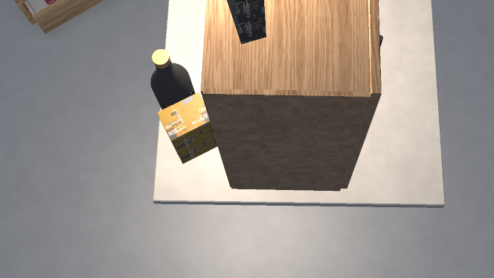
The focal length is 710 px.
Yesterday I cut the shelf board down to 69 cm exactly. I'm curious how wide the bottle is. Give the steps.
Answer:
Depth ≈ 133.6 cm
Edges: (151, 83), (184, 67)
Apparent size = √((184 - 151)² + (83 - 67)²) = 37 px
Physical size = depth × apparent size / focal length = 133.6 × 37 / 710 = 7.0 cm
